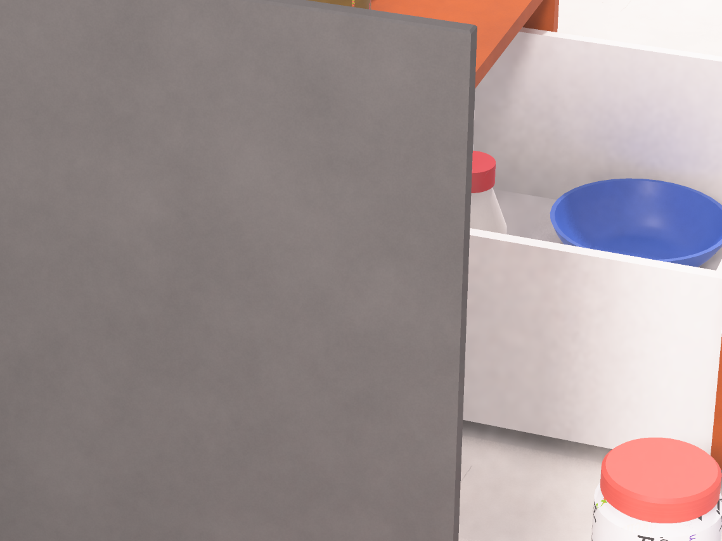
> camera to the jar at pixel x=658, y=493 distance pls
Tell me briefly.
Maybe 124.2 cm.
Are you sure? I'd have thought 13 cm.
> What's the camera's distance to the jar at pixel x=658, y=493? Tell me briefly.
I'd estimate 124.2 cm.
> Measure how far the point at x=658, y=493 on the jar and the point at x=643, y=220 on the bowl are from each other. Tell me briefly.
Estimated: 45.7 cm.
